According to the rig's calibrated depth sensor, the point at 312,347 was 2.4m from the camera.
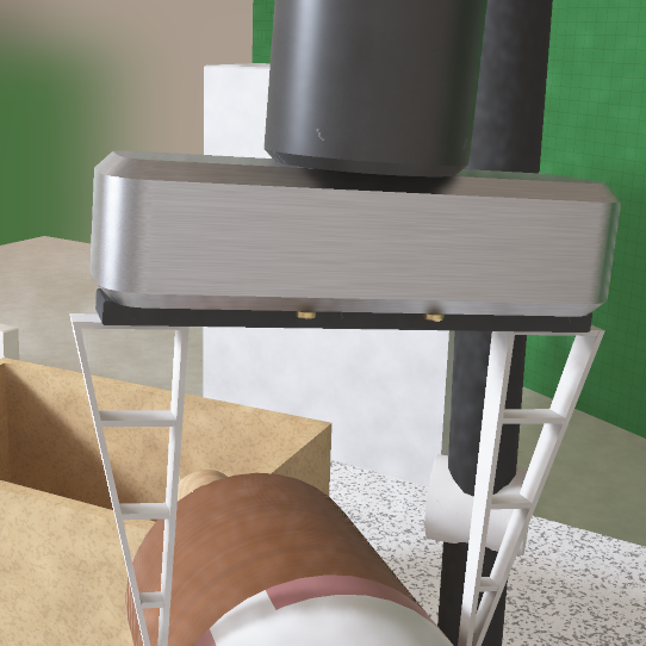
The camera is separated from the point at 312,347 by 2.4m.
